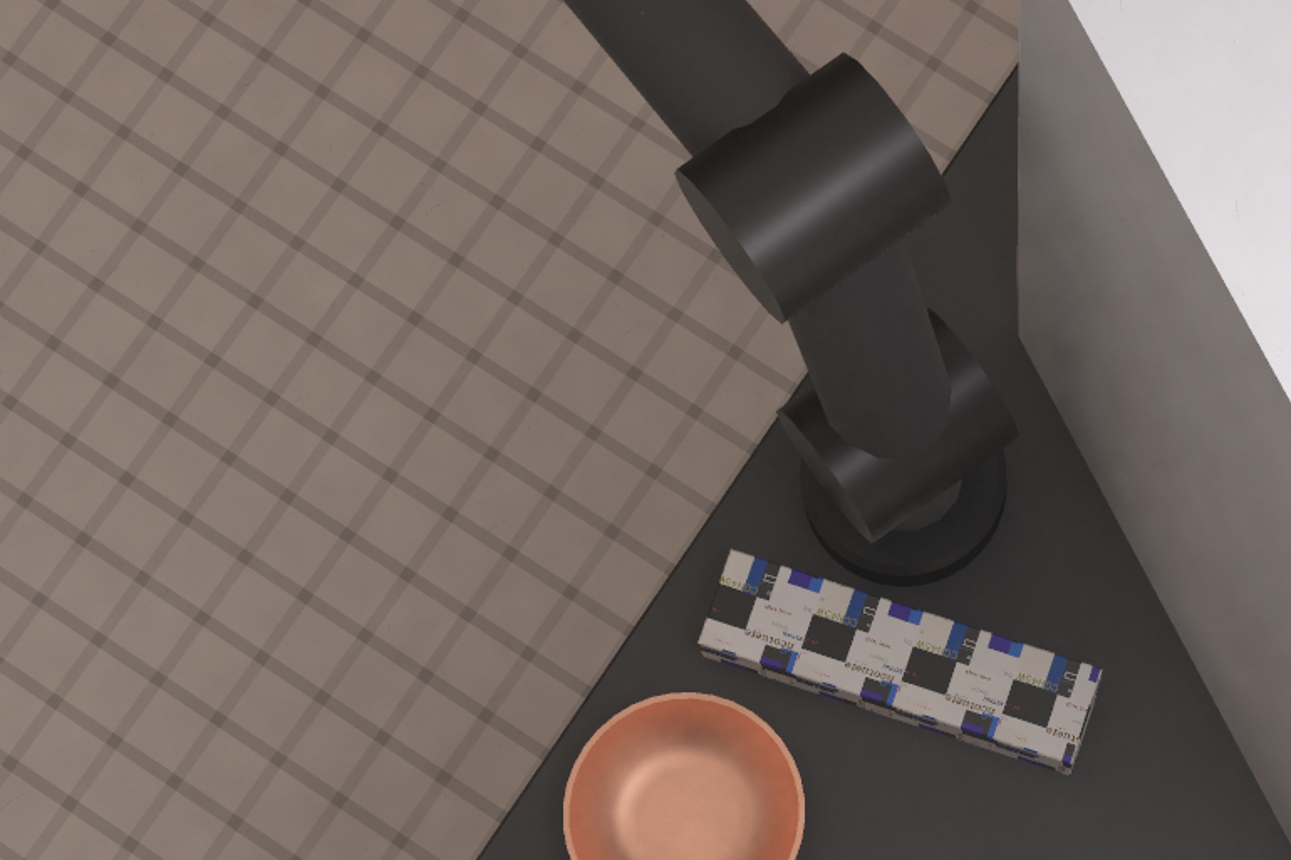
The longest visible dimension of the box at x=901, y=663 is 0.19 m.
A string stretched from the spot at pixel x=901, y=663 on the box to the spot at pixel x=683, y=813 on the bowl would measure 0.13 m.
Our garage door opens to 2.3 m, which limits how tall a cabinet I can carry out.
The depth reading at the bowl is 1.96 m.
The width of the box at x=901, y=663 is 0.05 m.
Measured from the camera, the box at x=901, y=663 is 1.95 m away.
